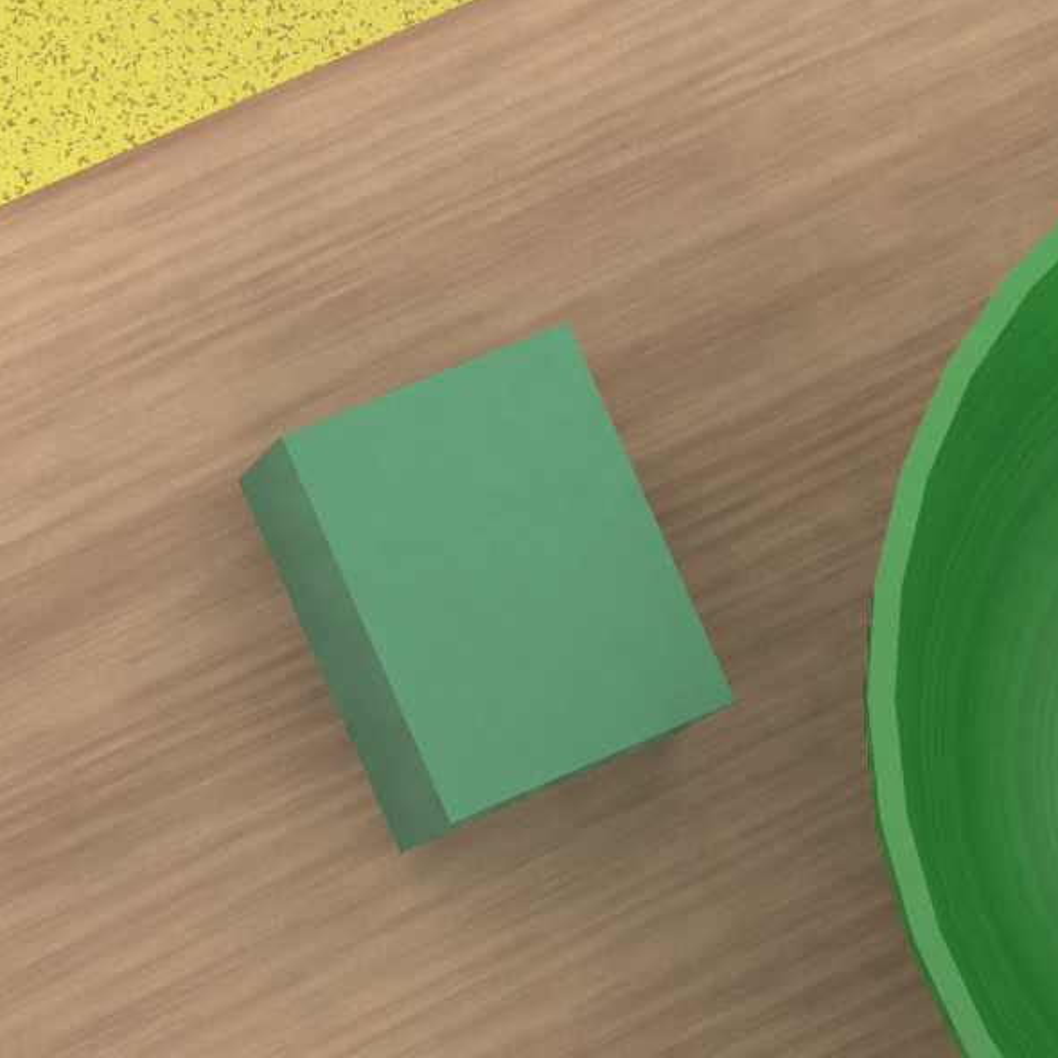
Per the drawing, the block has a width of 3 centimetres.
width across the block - 3 centimetres
